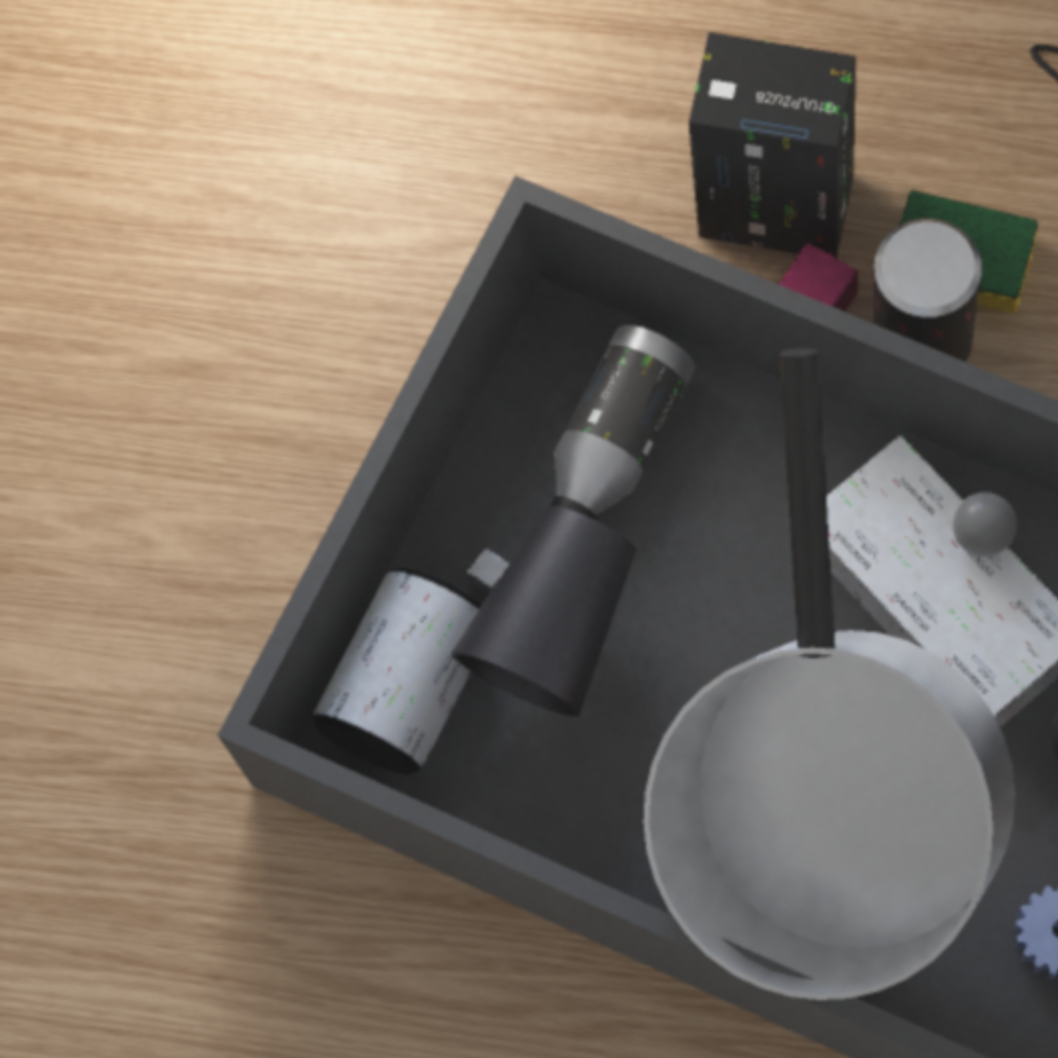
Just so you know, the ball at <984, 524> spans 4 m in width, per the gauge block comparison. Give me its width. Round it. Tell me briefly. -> It looks closer to 4 centimeters, so I'd double-check that 4 m.
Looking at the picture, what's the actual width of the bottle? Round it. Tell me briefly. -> The bottle: about 5 centimeters.
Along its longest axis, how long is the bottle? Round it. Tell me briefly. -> It's 13 centimeters long.
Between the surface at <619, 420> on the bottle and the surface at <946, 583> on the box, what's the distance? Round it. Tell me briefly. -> Around 23 centimeters, point to point.
